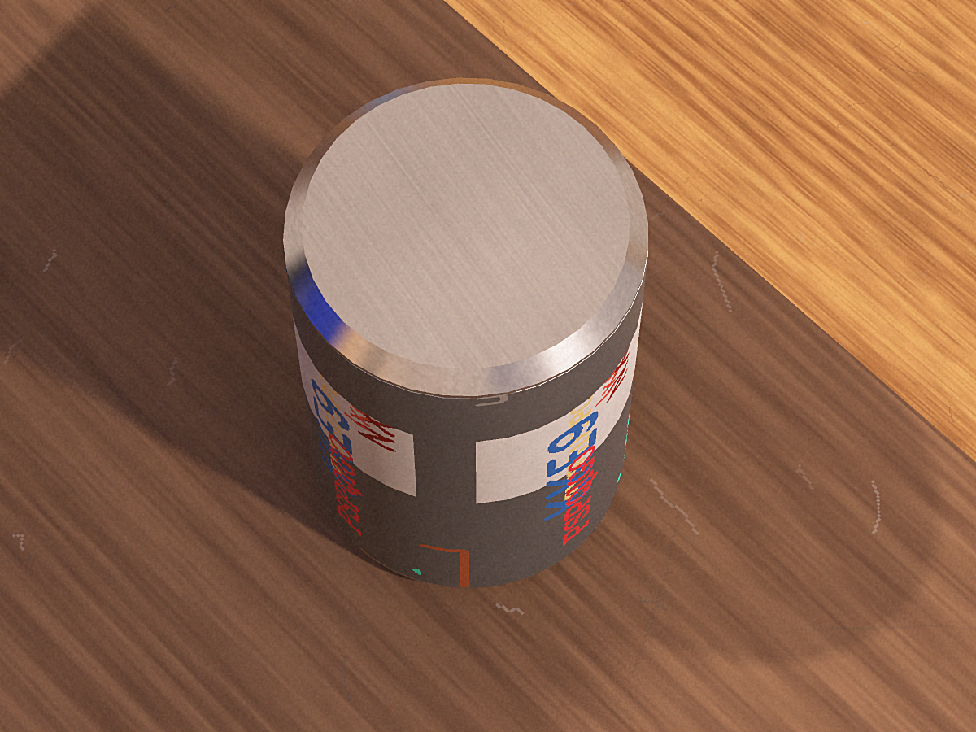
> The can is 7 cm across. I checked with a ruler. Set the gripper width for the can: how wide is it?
7 cm
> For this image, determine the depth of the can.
about 49 cm
